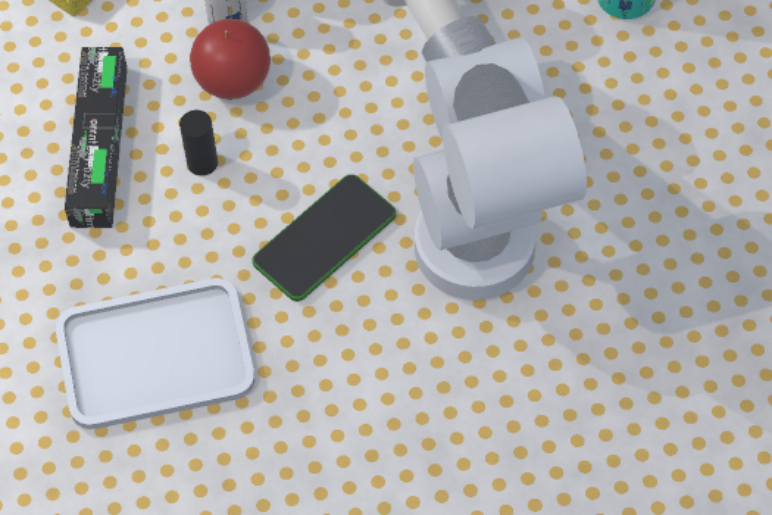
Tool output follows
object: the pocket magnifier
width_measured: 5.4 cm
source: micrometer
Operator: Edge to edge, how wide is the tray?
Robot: 18 cm
